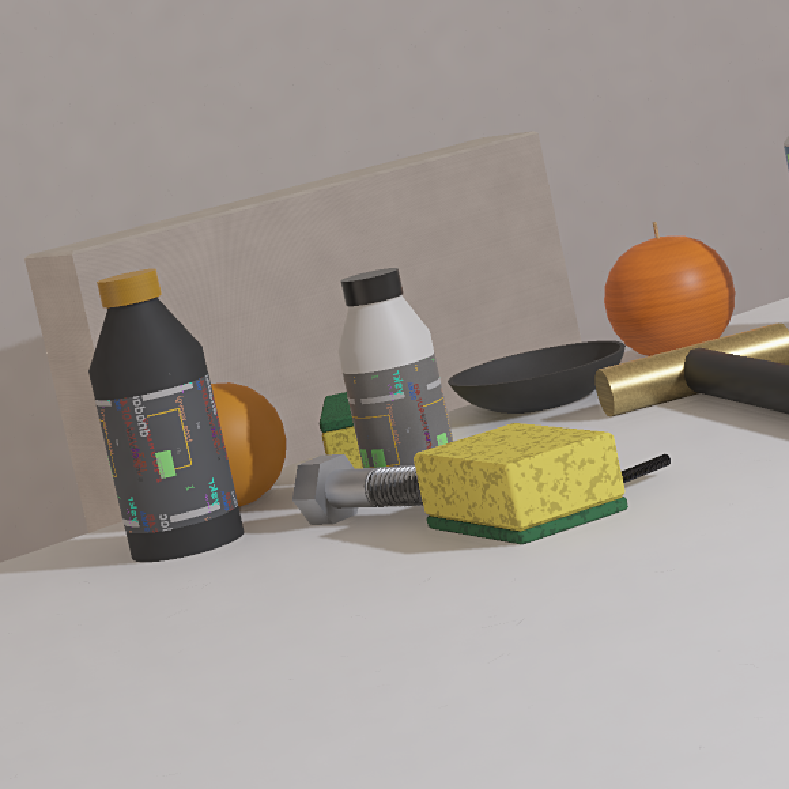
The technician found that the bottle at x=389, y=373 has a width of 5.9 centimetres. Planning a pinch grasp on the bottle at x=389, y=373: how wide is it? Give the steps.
Physical size ≈ 5.9 cm (from the question)
There's nothing to calculate: the width is 5.9 cm.
